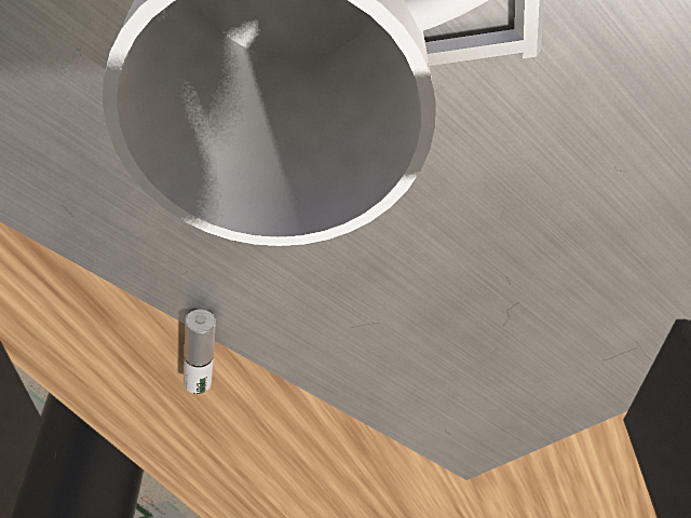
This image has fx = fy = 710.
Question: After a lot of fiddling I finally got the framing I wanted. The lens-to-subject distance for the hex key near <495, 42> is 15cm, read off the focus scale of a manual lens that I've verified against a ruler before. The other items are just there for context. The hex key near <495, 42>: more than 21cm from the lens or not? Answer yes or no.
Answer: No

